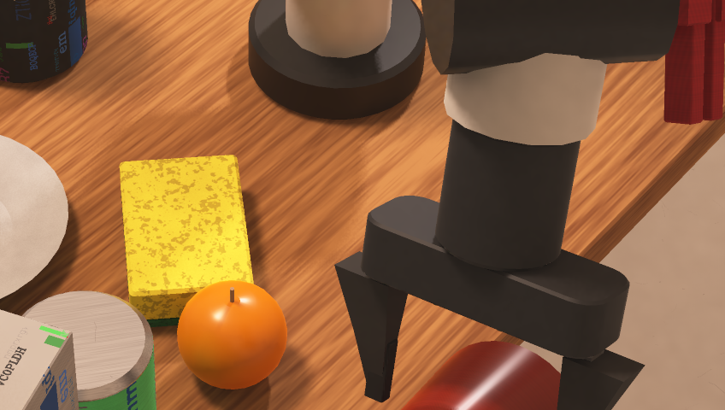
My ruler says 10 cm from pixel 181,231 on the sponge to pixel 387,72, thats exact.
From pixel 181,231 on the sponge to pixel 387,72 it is 10 cm.
